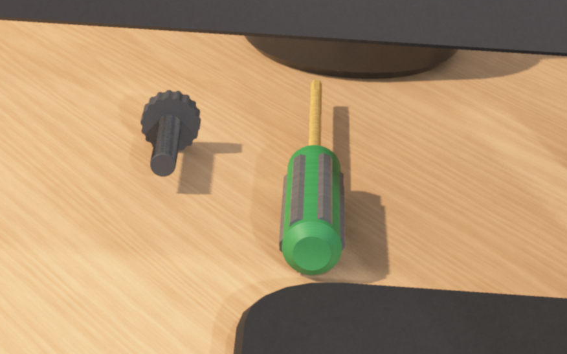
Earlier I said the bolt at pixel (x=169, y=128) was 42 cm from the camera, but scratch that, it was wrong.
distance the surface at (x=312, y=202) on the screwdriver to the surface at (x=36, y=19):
15.9 cm
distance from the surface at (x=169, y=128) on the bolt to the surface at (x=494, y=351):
14.8 cm
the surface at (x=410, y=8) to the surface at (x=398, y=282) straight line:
15.7 cm
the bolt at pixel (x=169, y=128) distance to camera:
46.9 cm
